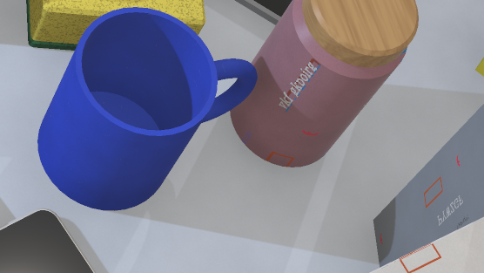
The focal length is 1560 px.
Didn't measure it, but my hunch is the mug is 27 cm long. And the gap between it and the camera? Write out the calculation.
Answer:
Actual size ~ 10.9 cm
Opposite edges: (82, 204), (188, 27)
Size in the image = sqrt((188 - 82)**2 + (204 - 27)**2) = 206 px
Depth = focal length * actual size / size in the image = 1560 * 10.9 / 206 = 82.5 cm
